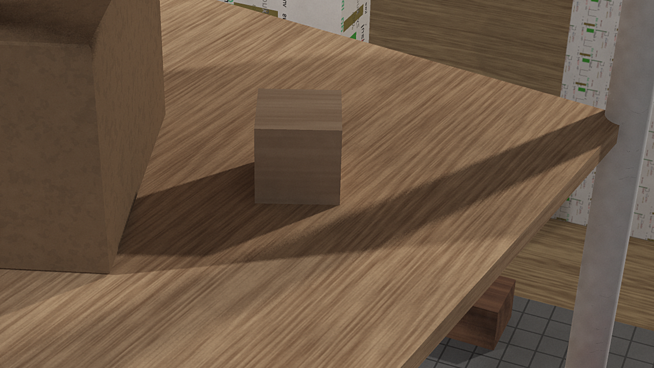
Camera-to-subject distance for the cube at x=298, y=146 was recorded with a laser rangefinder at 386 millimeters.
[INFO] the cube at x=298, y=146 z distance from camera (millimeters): 386
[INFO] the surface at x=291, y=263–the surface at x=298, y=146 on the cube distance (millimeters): 39
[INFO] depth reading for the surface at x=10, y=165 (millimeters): 344
